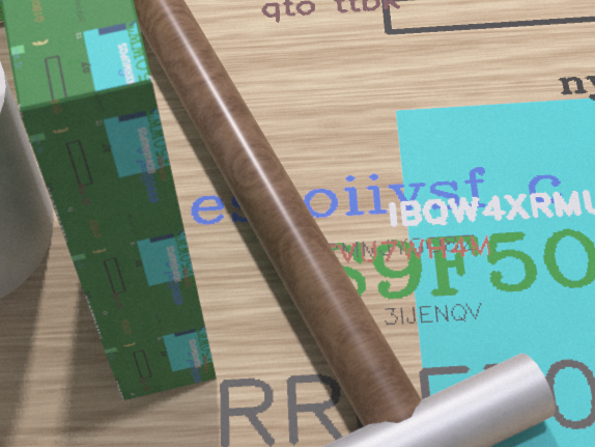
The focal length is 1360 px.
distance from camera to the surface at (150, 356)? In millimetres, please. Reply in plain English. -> It's roughly 519 mm from the lens.
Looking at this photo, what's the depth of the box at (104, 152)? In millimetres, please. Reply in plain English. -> Maybe 410 mm.
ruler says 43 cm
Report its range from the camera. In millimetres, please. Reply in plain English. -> It's 430 mm away.
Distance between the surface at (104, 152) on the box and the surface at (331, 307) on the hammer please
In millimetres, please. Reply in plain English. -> 160 mm
